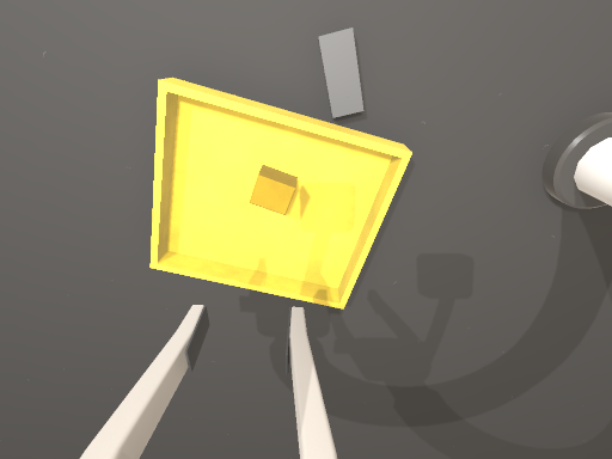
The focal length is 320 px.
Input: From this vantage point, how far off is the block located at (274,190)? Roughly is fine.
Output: 29 centimetres
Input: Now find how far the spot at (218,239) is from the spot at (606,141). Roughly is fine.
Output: 38 centimetres
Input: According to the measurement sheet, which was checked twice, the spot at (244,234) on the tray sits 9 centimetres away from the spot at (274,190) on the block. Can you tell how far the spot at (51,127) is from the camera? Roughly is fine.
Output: 32 centimetres
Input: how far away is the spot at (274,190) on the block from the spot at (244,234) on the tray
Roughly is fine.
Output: 9 centimetres
